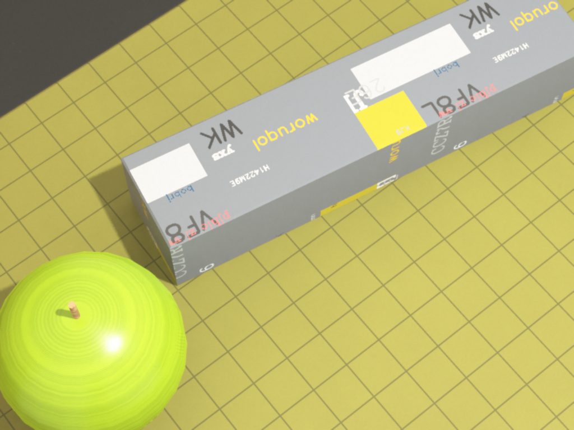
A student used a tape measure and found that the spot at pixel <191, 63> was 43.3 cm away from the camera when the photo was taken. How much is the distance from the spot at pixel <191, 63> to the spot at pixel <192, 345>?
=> About 10.9 cm
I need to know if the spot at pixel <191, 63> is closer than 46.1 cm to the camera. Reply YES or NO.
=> YES
